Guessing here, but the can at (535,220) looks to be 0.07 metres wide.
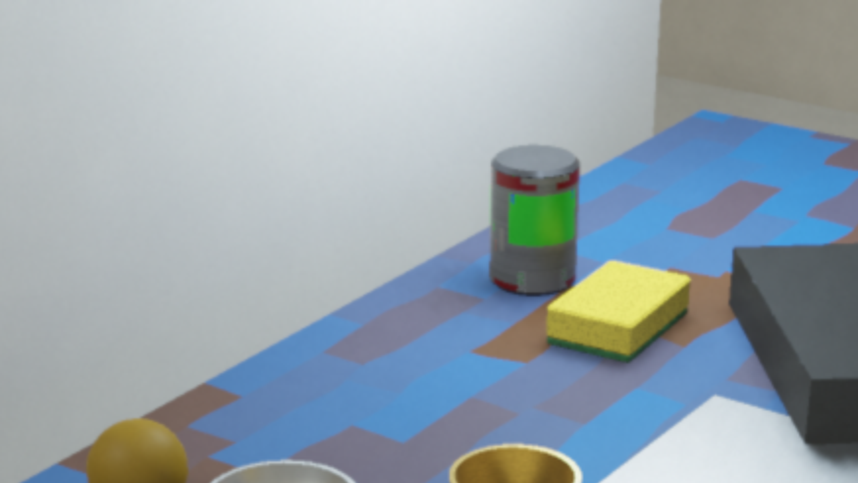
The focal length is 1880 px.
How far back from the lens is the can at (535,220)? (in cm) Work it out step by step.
Real span ~ 7.1 cm
Endpoints: (491, 219), (578, 222)
Span in the image = sqrt((578 - 491)**2 + (222 - 219)**2) = 87 px
Depth = focal length * real span / span in the image = 1880 * 7.1 / 87 = 153.4 cm
